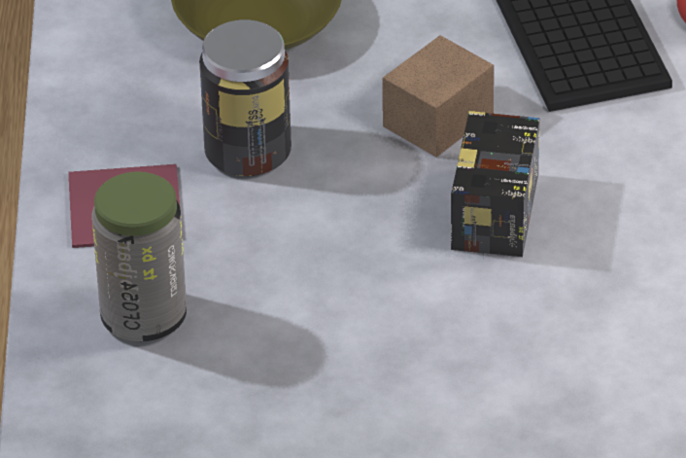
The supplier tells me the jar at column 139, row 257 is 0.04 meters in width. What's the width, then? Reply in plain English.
Measured across, the jar at column 139, row 257 comes to 0.04 meters.
